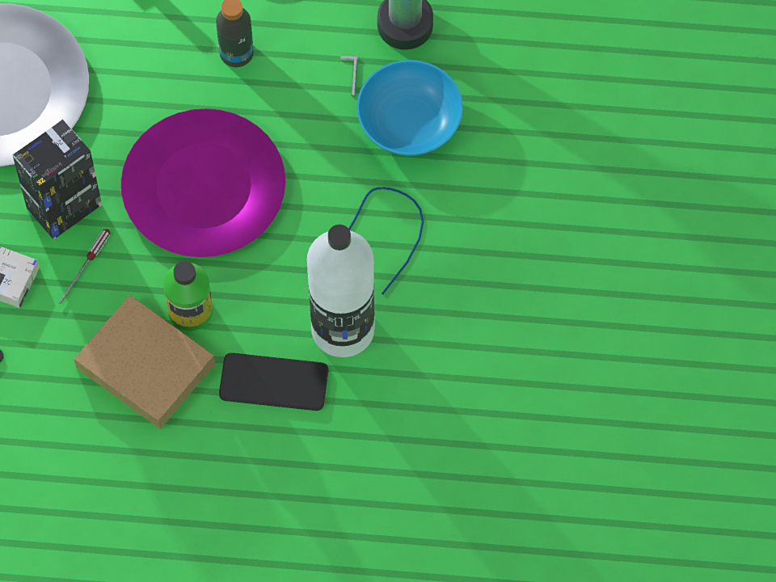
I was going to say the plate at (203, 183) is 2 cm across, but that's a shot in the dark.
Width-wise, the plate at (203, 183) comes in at 23 cm.
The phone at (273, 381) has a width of 7 cm.
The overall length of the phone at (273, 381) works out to 15 cm.
